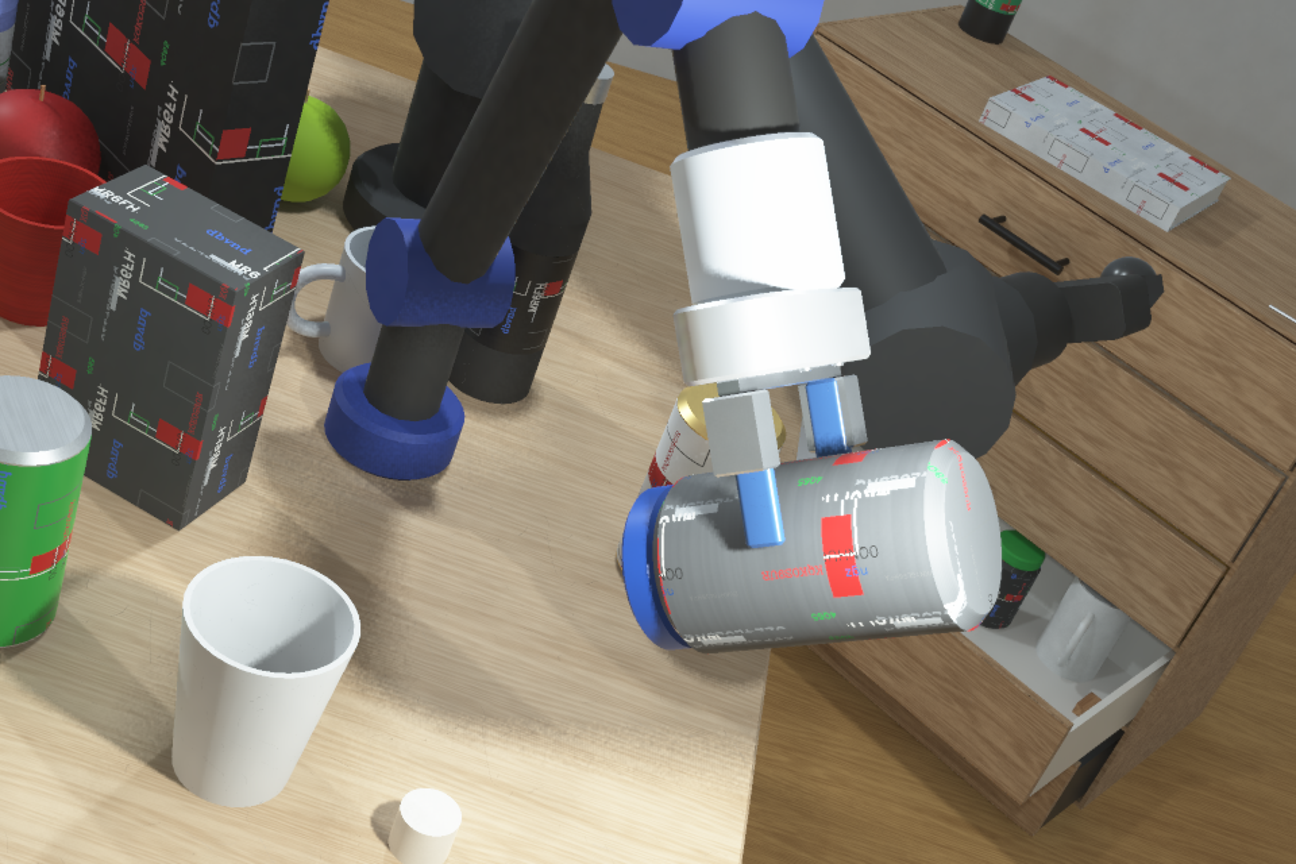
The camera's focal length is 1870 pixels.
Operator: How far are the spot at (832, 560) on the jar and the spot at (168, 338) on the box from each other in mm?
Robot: Approx. 408 mm.
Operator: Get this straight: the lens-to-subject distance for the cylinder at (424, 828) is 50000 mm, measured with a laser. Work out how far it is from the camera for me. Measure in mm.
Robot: Roughly 869 mm. The 50000 mm figure must have the wrong number or unit.
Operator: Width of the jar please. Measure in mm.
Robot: Approx. 74 mm.
